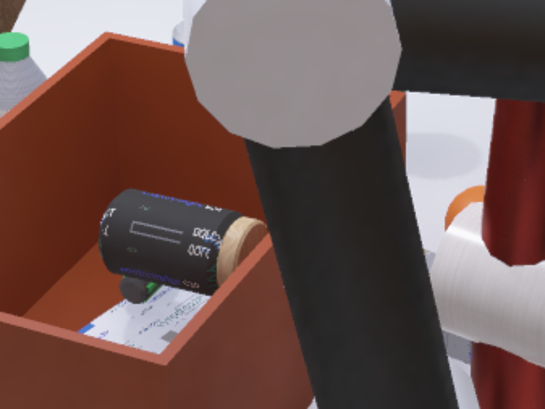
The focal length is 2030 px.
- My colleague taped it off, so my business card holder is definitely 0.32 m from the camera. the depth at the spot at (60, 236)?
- 1.61 m.
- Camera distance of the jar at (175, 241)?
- 1.41 m.
